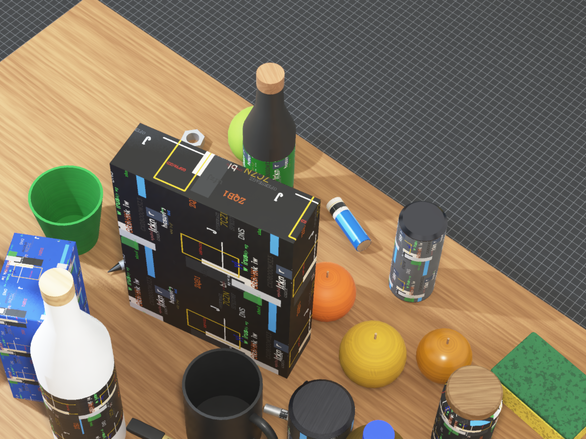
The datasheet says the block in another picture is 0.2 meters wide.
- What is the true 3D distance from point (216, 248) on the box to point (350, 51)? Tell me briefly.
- About 1.41 meters, straight-line.
